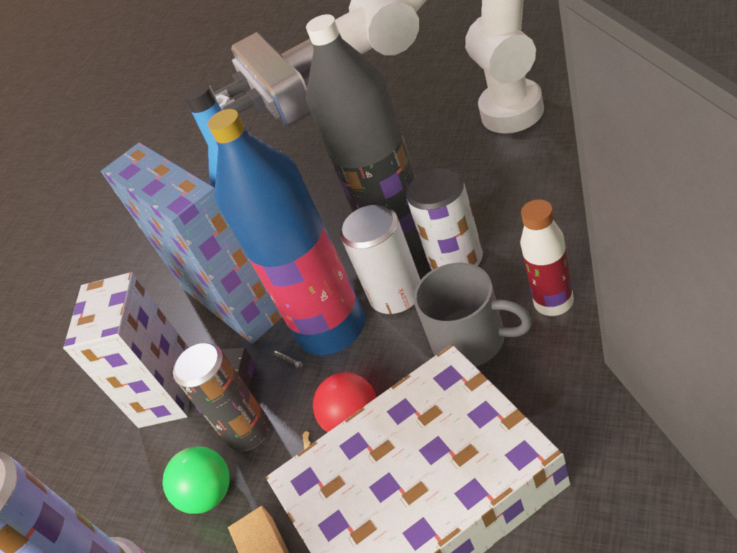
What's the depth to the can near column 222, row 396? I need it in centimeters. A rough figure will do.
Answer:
78
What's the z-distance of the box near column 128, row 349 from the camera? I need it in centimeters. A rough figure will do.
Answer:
81
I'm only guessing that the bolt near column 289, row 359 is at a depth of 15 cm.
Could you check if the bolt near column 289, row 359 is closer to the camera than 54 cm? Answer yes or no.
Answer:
no
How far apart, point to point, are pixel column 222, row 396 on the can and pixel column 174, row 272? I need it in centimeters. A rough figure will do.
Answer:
29
